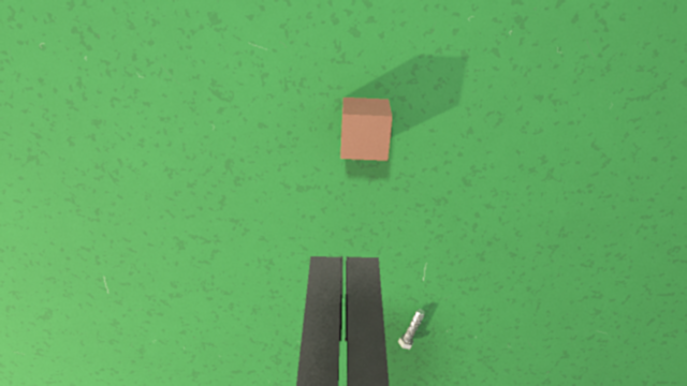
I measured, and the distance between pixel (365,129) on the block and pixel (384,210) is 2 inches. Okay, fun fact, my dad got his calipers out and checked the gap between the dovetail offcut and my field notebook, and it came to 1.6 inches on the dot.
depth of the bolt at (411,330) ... 10 inches.
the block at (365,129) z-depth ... 7 inches.
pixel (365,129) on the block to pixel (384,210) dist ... 2 inches.
